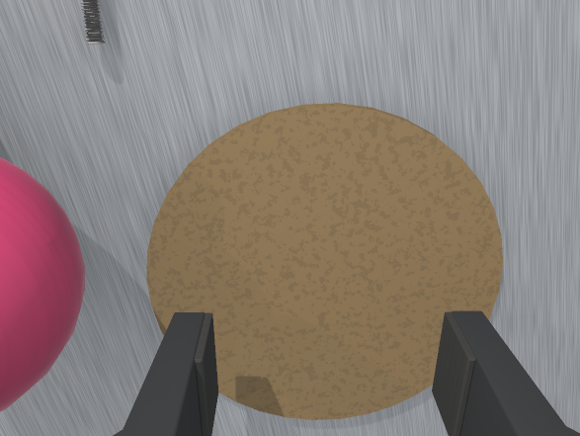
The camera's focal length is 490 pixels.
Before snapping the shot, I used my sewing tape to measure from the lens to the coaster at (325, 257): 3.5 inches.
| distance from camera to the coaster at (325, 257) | 3.5 inches |
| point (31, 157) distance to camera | 3.3 inches |
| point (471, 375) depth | 2.7 inches |
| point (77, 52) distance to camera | 3.1 inches |
